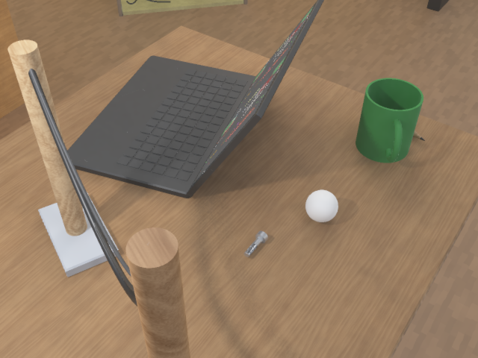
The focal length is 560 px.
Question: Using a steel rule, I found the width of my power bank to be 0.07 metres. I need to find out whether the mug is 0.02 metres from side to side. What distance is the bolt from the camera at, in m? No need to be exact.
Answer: ~0.71 metres

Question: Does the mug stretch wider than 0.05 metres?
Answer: yes

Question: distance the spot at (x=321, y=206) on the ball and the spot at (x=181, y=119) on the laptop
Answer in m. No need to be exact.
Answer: ~0.29 metres

